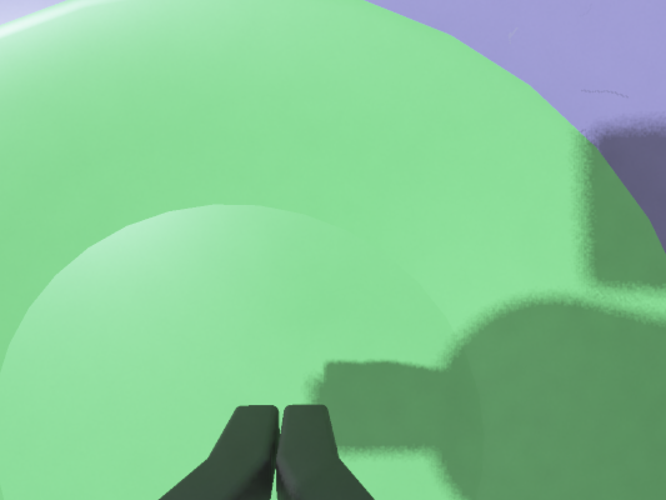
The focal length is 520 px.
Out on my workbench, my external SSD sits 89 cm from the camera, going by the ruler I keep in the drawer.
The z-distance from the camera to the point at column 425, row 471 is 15.7 cm.
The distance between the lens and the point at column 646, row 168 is 14.6 cm.
